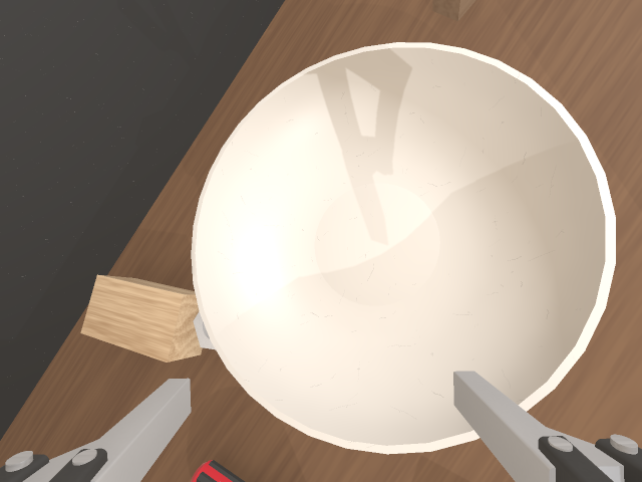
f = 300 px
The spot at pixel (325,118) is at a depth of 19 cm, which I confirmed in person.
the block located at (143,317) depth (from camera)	20 cm.
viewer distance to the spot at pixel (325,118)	19 cm.
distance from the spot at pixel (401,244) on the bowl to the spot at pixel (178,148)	58 cm.
